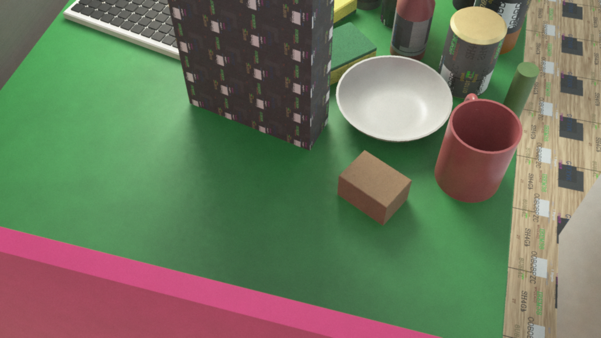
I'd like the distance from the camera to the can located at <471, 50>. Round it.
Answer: Approximately 0.79 metres.
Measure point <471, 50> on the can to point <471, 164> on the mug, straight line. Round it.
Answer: Approximately 0.17 metres.
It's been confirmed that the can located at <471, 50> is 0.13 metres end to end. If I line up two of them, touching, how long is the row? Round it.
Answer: 0.26 metres.
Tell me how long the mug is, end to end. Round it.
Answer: Approximately 0.13 metres.
